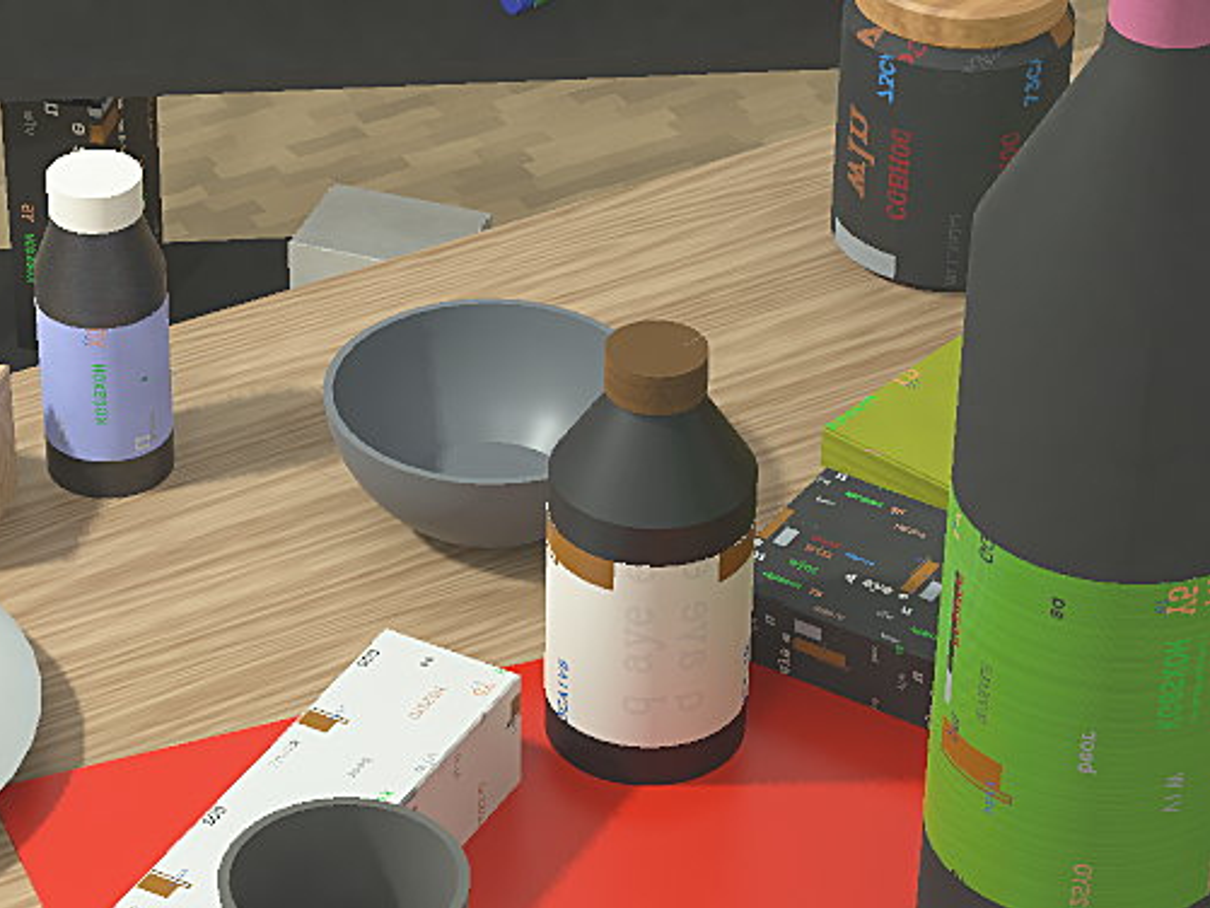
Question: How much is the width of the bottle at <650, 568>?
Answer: About 6 cm.

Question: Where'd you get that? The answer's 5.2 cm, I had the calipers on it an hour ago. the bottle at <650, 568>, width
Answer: It's 5.2 cm, as stated.

